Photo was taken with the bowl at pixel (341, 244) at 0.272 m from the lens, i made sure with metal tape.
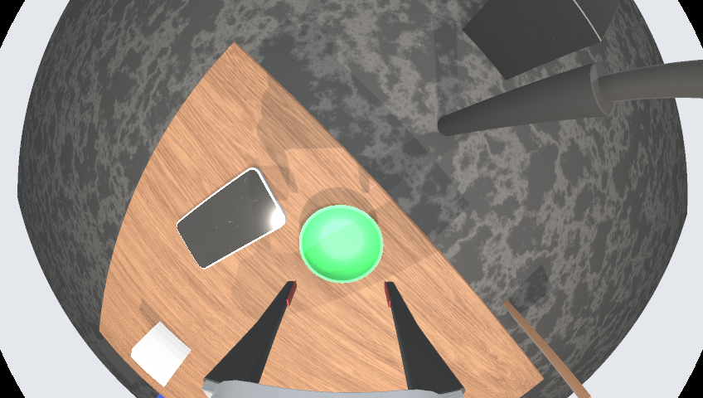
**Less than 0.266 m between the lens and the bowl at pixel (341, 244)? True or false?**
false

